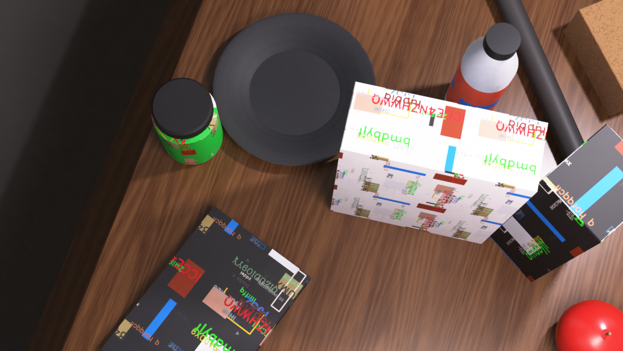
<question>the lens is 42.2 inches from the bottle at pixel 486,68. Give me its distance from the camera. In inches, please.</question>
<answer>The depth is 42.2 inches.</answer>
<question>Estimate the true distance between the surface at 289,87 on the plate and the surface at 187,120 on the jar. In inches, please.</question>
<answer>I get 8 inches.</answer>
